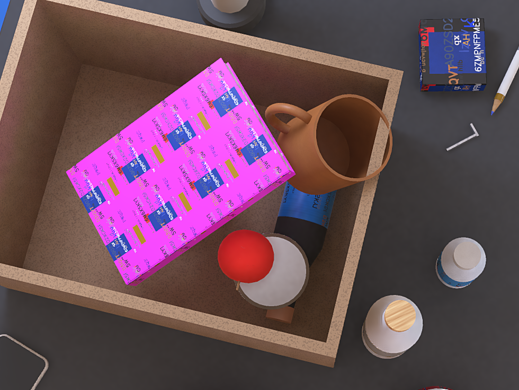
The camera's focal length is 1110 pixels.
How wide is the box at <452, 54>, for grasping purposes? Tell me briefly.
For the box at <452, 54>, the width is 0.08 m.
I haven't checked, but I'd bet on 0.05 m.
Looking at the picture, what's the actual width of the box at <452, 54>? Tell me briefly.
For the box at <452, 54>, the width is 0.08 m.
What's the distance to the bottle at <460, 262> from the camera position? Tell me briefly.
The bottle at <460, 262> has a depth from the camera of 1.22 m.
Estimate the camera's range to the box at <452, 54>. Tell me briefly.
The distance between the lens and the box at <452, 54> is 1.34 m.
